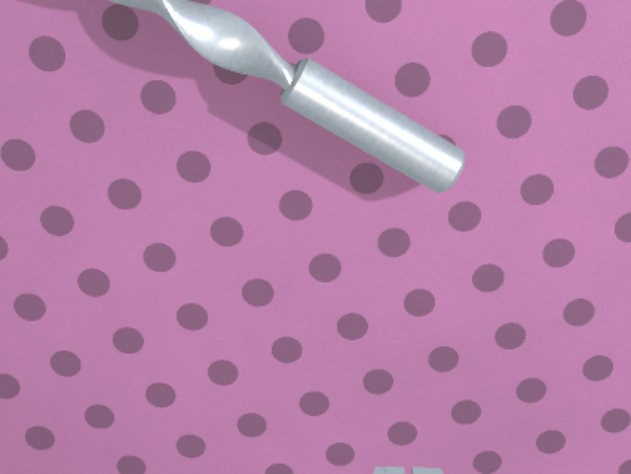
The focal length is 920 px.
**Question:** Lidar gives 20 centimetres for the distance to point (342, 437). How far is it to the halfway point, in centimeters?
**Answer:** 10

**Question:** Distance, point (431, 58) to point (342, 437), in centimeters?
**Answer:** 8.5

